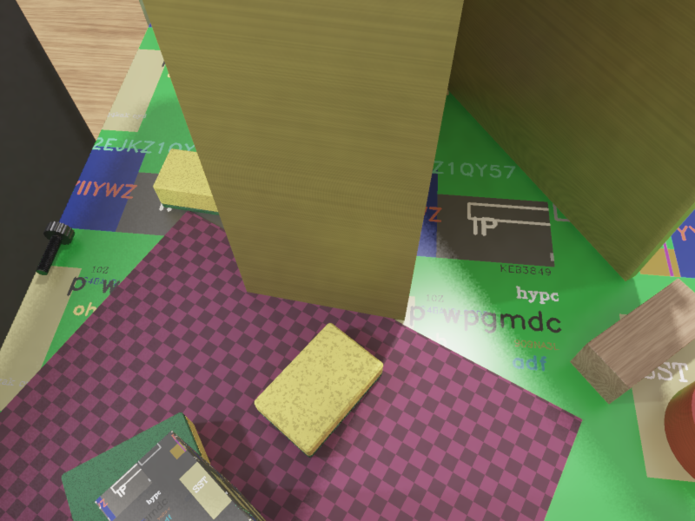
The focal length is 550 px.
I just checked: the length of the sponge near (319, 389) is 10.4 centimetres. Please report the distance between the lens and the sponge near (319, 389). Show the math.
True size ≈ 10.4 cm (from the question)
Edge pixels: (280, 431), (359, 346)
Size in pixels = √((359 - 280)² + (431 - 346)²) = 116 px
Depth = focal length · true size / size in pixels = 550 · 10.4 / 116 = 49.3 cm
